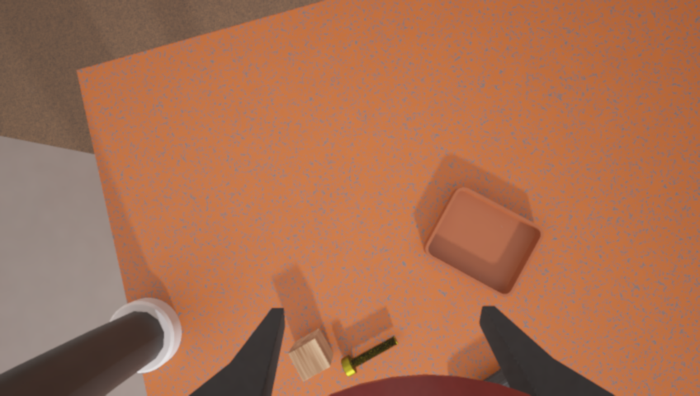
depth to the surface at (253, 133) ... 46.3 centimetres.
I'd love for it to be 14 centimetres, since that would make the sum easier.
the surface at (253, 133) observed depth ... 46.3 centimetres.
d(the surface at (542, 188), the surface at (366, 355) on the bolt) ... 30.1 centimetres.
